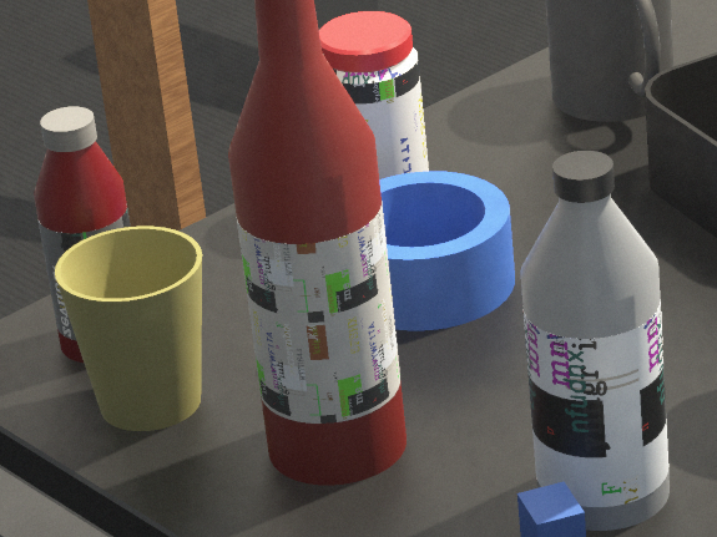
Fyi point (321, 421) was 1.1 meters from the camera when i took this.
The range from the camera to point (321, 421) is 1.1 meters.
